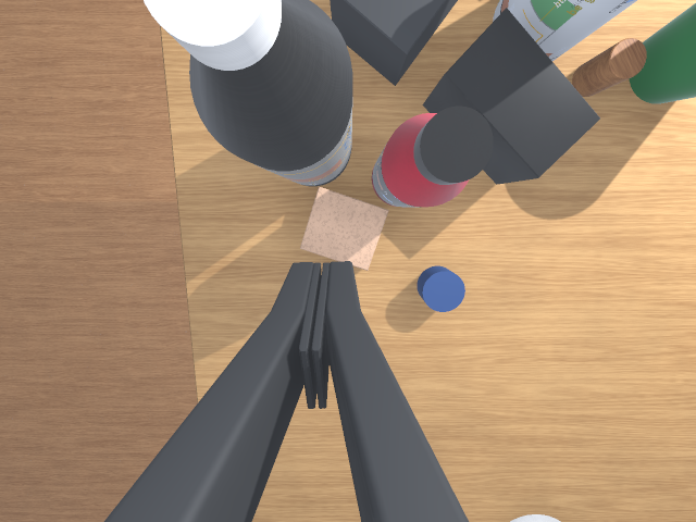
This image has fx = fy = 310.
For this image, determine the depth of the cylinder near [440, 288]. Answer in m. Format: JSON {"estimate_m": 0.263}
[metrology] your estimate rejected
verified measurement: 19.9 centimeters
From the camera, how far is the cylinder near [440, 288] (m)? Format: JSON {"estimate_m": 0.199}
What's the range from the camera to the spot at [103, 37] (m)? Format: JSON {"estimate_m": 0.698}
